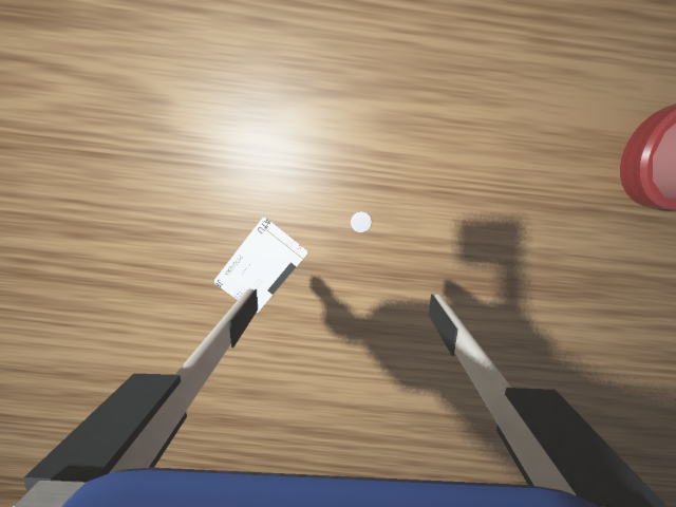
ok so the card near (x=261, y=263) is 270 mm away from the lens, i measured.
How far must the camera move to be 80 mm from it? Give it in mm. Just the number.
190
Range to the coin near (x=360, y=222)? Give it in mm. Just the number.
259
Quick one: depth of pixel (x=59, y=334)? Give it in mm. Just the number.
290
